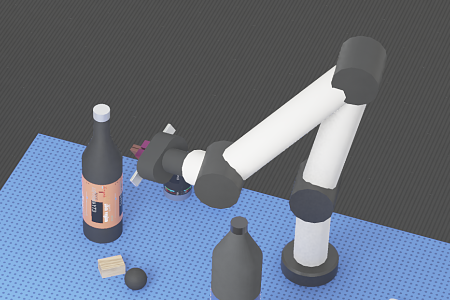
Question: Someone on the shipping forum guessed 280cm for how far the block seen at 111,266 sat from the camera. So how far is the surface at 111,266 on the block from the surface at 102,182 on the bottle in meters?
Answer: 0.16

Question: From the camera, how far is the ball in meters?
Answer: 3.85

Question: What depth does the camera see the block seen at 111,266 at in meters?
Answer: 3.89

